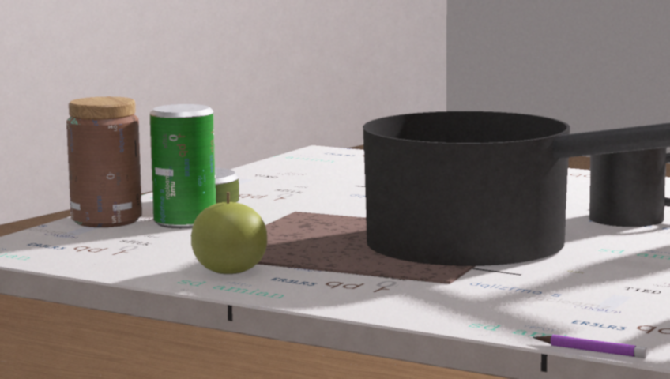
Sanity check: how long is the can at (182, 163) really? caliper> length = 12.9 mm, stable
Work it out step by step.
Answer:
12.9 mm can't be right, so I'll go by the picture.
Depth ≈ 158.4 cm
Edge pixels: (181, 104), (185, 228)
Size in pixels = √((185 − 181)² + (228 − 104)²) = 124 px
Focal length ≈ 1530 px
Physical size = depth × size in pixels ÷ focal length = 158.4 × 124 ÷ 1530 = 12.8 cm
